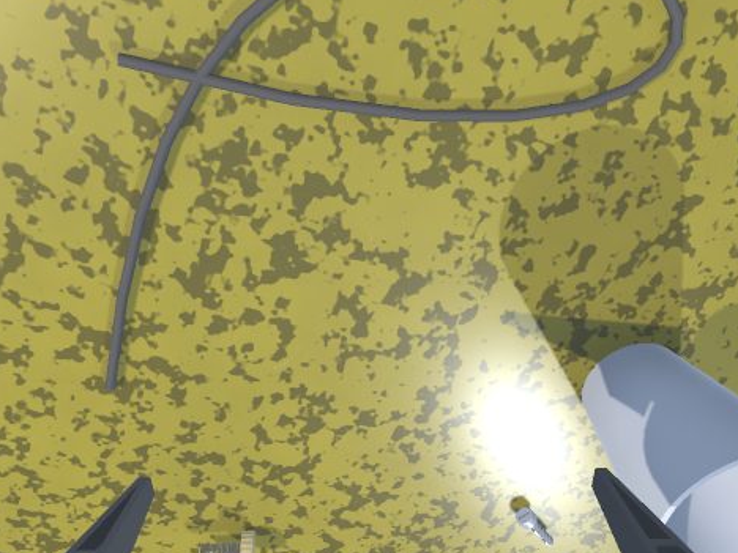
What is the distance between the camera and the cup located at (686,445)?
The camera is 21.1cm from the cup located at (686,445).
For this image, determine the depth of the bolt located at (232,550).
Somewhere near 30cm.
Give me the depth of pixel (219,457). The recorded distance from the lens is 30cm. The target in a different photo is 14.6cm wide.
The stated value is 30cm.
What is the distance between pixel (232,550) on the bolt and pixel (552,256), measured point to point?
25cm
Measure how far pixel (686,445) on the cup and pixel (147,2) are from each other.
27.7cm
